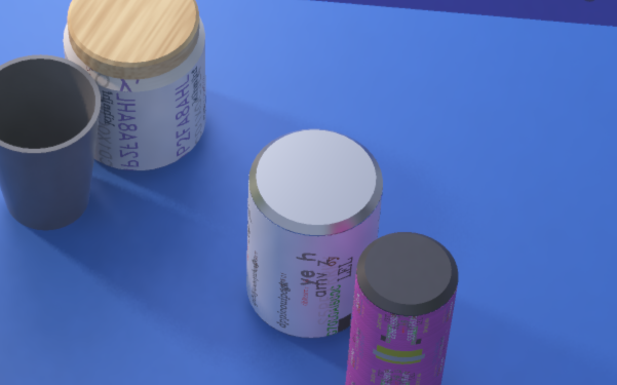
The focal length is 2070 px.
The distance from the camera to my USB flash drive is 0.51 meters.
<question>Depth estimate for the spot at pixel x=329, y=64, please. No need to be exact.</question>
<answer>1.34 meters.</answer>
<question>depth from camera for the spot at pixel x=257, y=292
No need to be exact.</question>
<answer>1.2 meters.</answer>
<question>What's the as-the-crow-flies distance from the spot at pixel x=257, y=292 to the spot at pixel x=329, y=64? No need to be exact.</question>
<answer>0.2 meters.</answer>
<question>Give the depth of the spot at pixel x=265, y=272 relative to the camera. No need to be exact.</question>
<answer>1.17 meters.</answer>
